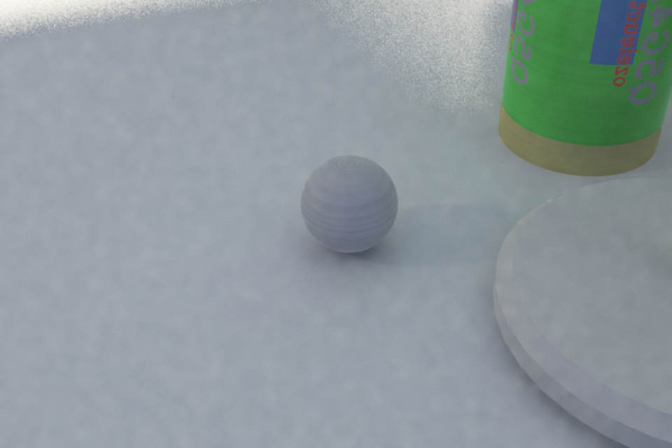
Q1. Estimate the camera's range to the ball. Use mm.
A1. 263

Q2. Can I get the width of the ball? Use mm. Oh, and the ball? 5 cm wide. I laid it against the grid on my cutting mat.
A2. 50

